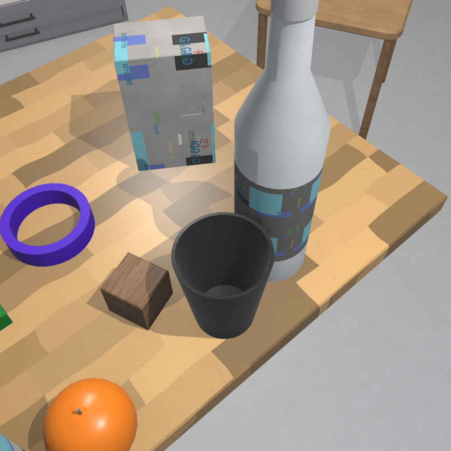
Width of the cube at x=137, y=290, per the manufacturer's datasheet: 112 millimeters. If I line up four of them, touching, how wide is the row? 448 millimeters
